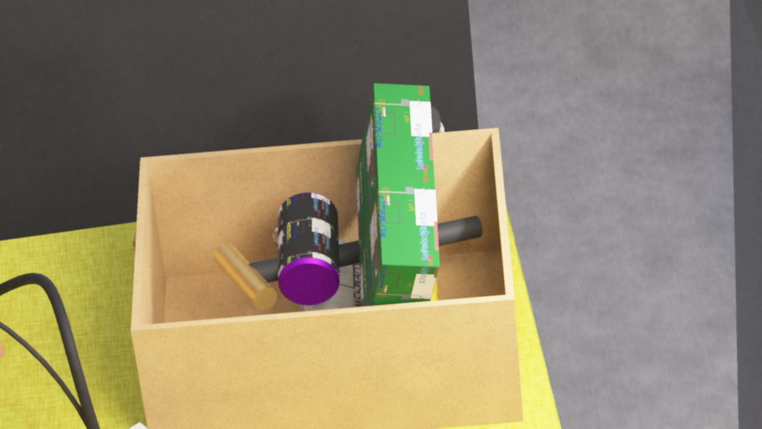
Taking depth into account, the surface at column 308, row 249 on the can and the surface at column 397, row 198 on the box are 0.14 m apart.
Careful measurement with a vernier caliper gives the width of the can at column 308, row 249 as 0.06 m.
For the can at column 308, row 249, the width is 0.06 m.
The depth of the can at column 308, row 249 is 3.16 m.
